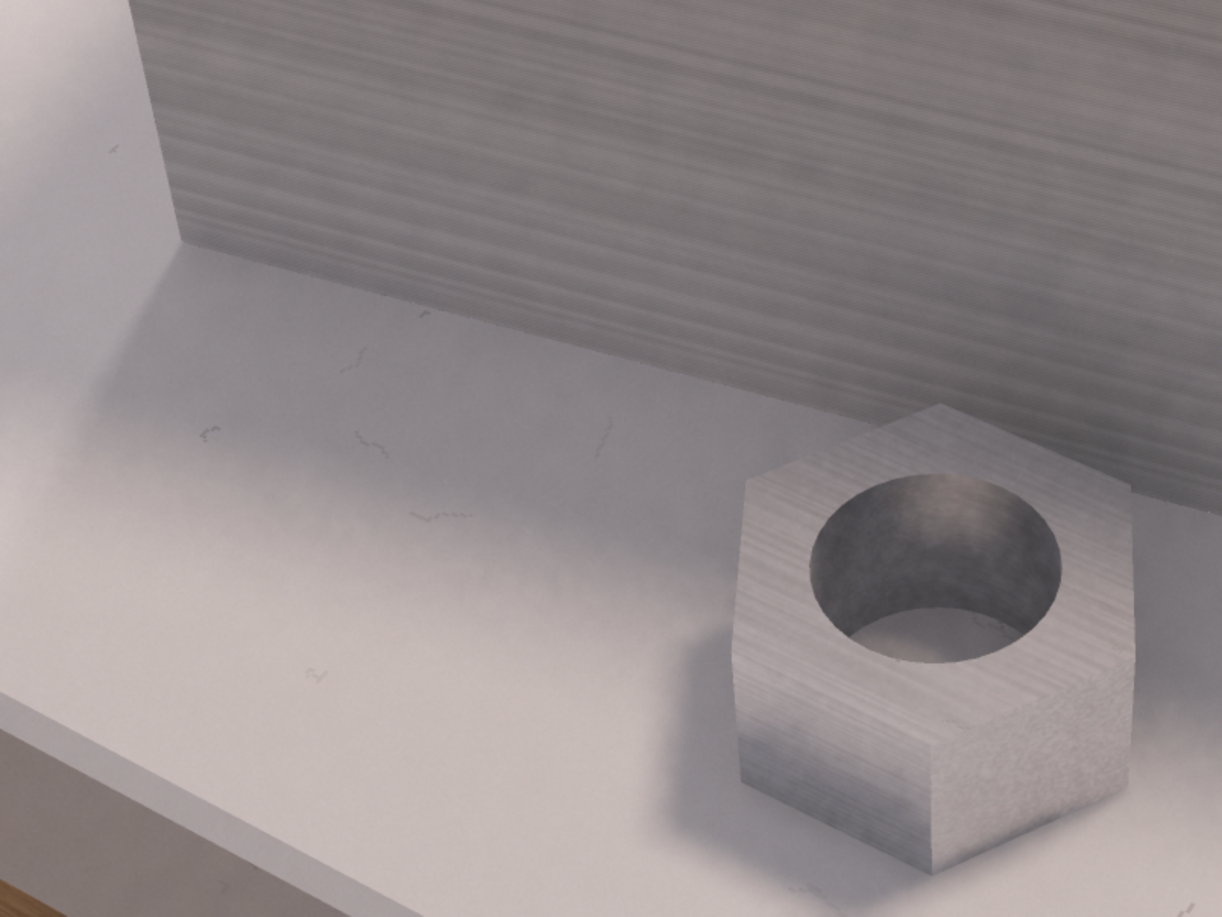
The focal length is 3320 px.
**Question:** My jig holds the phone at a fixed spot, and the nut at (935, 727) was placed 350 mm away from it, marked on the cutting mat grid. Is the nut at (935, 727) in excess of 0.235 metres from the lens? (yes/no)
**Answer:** yes

